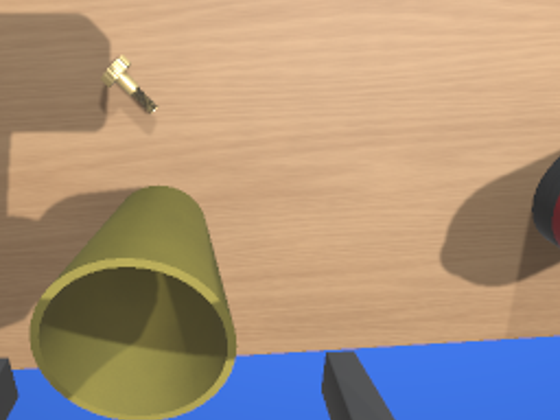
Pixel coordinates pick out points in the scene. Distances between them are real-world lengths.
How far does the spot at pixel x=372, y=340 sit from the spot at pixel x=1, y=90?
Straight line: 24.1 centimetres.
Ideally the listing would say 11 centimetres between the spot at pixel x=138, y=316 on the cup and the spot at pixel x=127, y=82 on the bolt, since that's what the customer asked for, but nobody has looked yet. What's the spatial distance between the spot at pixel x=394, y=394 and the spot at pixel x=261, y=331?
It comes to 120.3 centimetres.
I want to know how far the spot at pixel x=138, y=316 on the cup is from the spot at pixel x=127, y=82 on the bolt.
Estimated: 10.4 centimetres.
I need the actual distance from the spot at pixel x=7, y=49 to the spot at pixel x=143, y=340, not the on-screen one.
My estimate is 14 centimetres.
